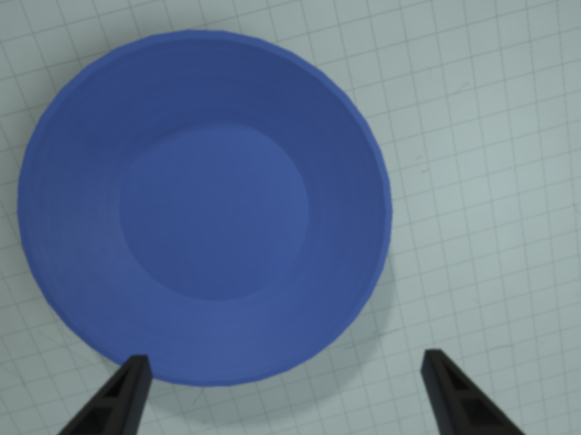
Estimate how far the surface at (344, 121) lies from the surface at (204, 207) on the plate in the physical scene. 2.9in
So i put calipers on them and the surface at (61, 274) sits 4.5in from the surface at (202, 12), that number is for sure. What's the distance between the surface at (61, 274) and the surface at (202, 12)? 4.5in
